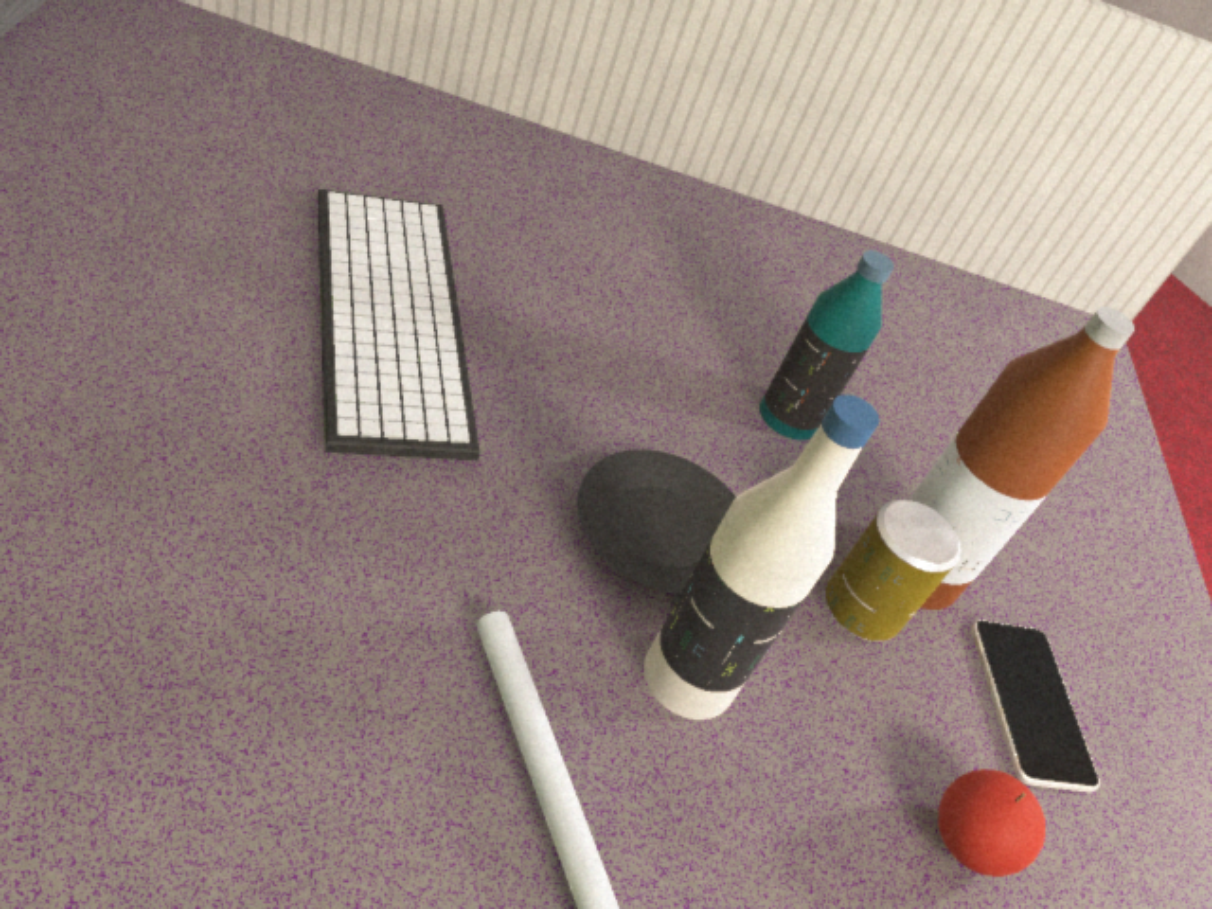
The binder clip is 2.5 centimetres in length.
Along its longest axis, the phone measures 15.6 centimetres.
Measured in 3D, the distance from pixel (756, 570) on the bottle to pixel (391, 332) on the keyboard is 46.2 centimetres.
